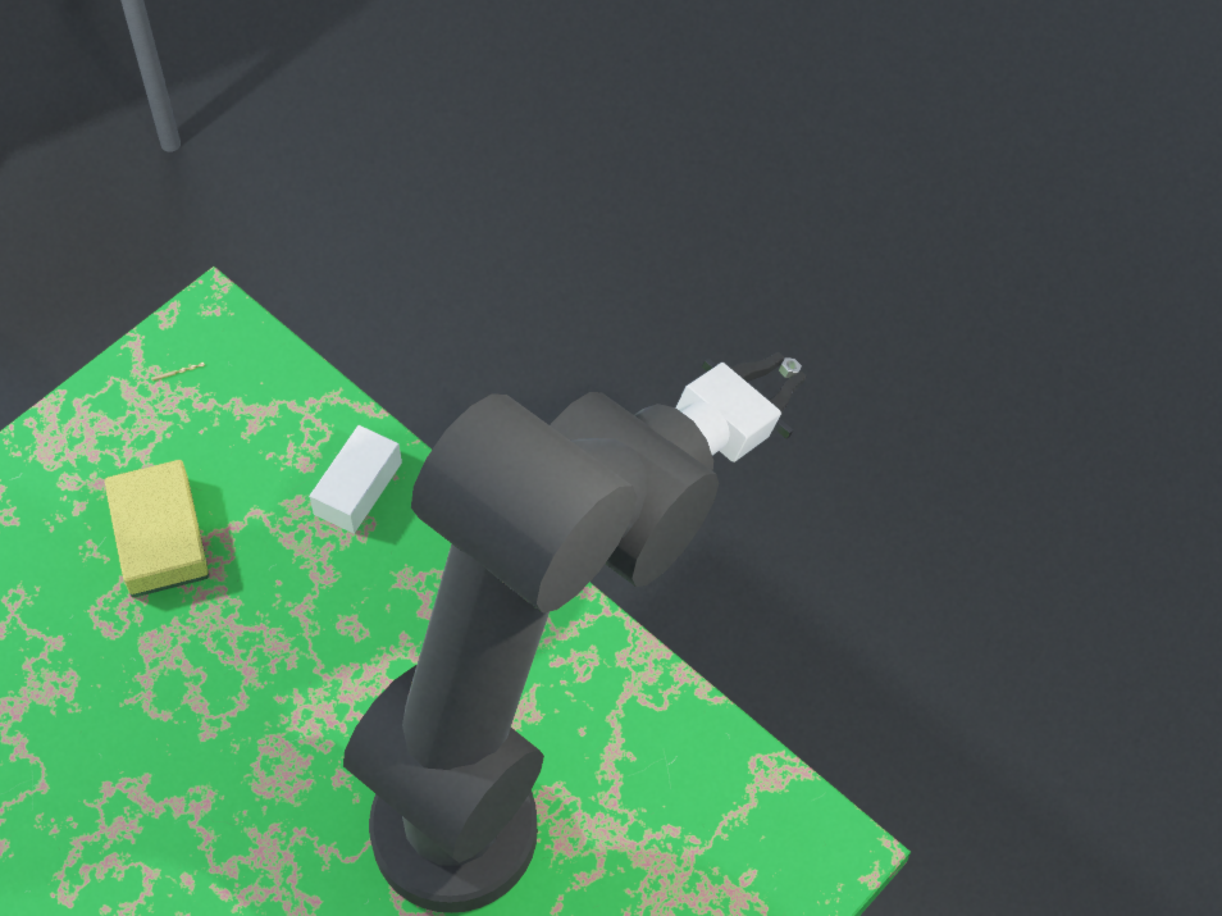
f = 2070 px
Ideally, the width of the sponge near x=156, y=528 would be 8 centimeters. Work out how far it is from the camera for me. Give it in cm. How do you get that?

Actual size ≈ 7.2 cm
Opposite edges: (116, 537), (196, 520)
Apparent size = √((196 - 116)² + (537 - 520)²) = 82 px
Depth = focal length × actual size / apparent size = 2070 × 7.2 / 82 = 181.8 cm
